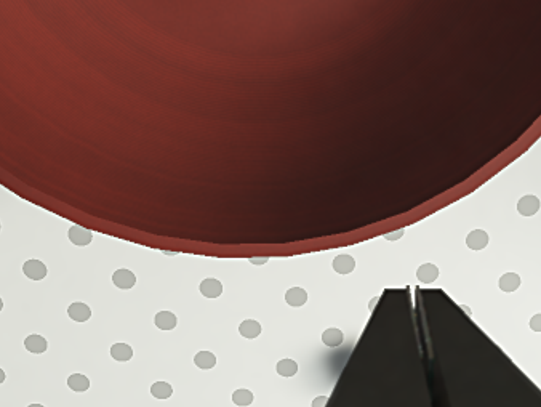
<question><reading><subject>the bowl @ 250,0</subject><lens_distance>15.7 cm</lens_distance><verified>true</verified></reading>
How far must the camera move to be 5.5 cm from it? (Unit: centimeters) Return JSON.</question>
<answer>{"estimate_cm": 10.2}</answer>
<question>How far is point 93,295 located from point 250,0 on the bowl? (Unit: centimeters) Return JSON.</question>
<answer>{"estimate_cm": 8.5}</answer>
